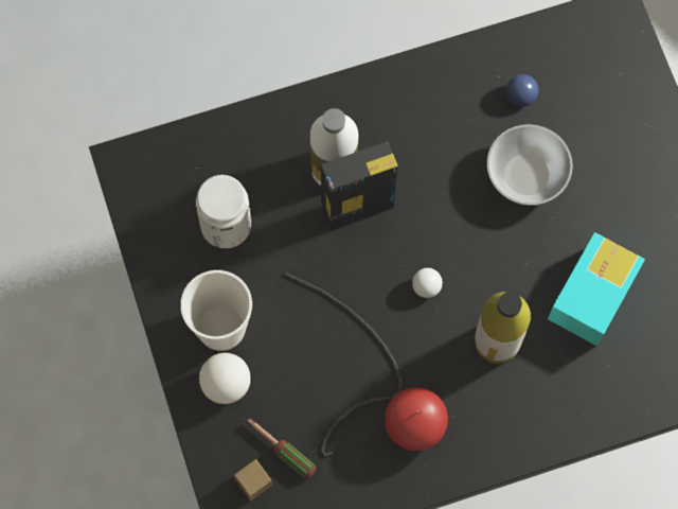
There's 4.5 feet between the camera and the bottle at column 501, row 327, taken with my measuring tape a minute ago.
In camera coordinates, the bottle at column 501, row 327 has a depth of 4.5 feet.
